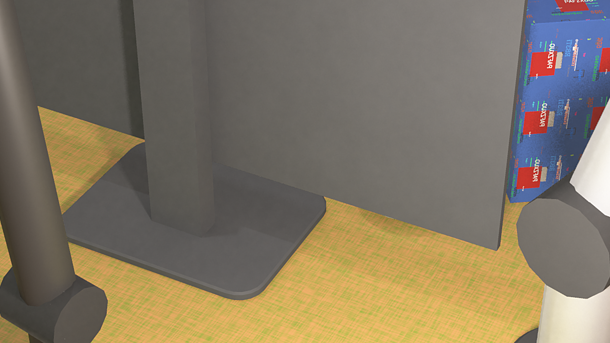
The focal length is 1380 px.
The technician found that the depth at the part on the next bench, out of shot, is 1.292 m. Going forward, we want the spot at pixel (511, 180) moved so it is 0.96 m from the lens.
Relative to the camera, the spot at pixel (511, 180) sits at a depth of 1.333 m.
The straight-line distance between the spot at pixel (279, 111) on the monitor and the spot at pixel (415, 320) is 0.219 m.
